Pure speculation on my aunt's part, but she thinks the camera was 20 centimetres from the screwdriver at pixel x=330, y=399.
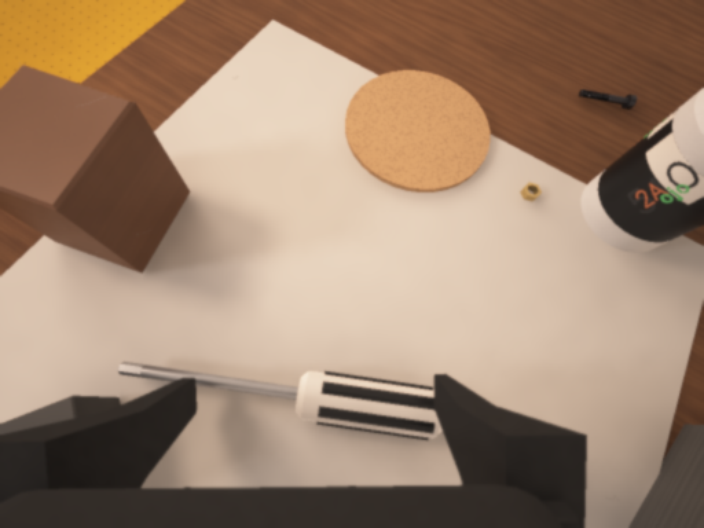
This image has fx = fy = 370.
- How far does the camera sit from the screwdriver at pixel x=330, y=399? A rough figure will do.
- 16 centimetres
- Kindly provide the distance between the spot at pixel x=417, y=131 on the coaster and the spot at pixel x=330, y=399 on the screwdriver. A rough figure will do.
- 17 centimetres
